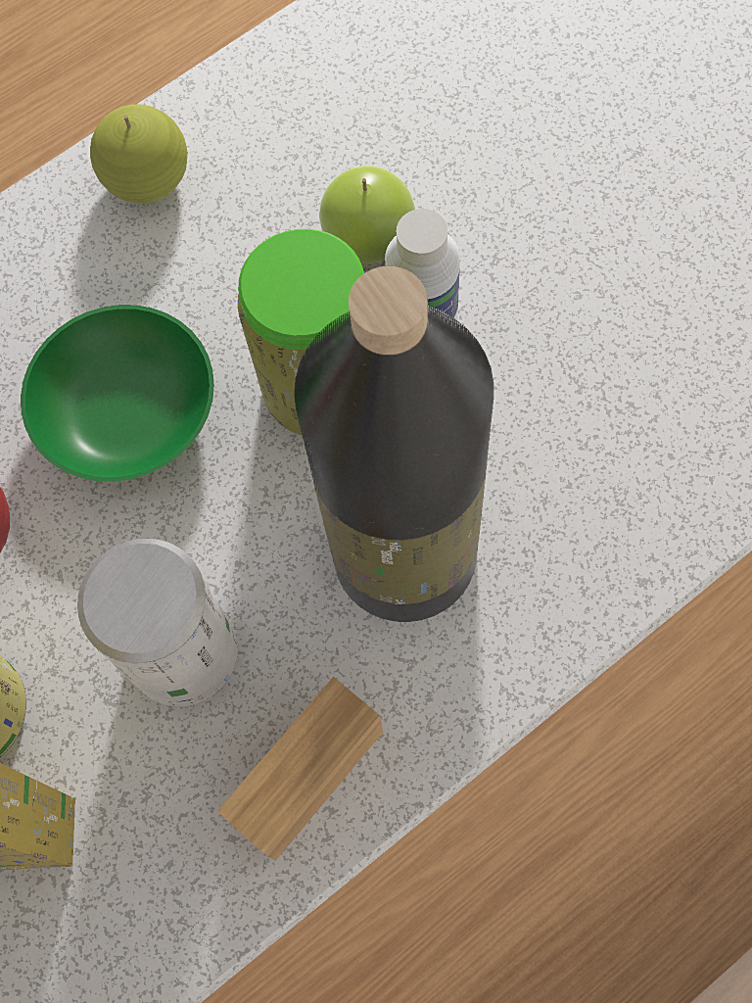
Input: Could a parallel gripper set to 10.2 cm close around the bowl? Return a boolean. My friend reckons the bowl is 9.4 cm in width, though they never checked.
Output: False
